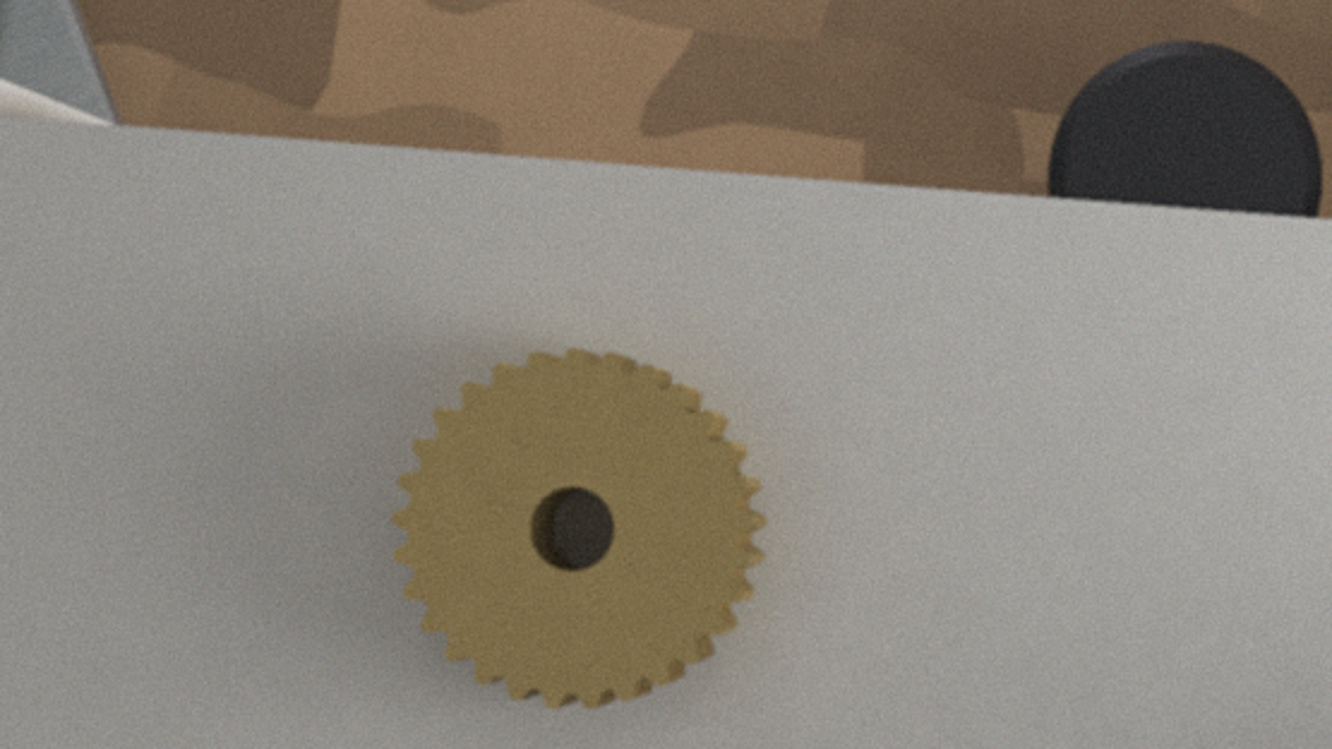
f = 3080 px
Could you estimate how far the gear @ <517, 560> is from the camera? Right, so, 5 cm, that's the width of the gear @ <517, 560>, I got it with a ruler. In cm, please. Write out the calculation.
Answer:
Actual size = 5.0 cm (as stated)
Endpoints: (404, 528), (757, 528)
Size in the image = 757 - 404 = 353 px
Depth = focal length · actual size / size in the image = 3080 · 5.0 / 353 = 43.6 cm
